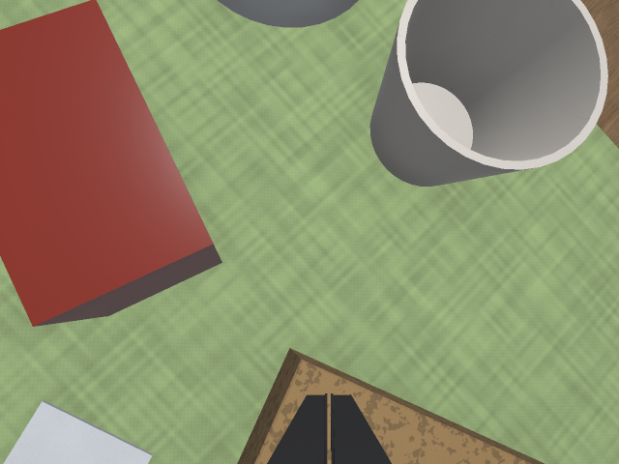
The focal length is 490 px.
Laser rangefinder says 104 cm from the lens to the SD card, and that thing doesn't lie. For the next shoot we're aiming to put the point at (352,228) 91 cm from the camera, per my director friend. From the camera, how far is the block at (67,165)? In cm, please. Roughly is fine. 15
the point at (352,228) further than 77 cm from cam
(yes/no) no
